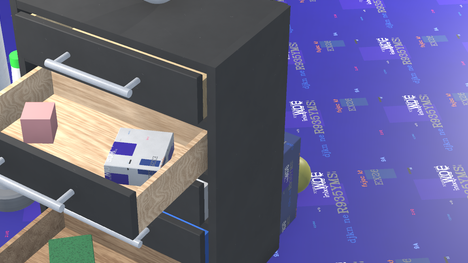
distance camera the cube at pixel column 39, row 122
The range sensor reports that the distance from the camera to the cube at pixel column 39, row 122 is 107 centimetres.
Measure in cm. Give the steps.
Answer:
Depth ~ 107.0 cm (from the question)
So the depth is 107.0 cm.
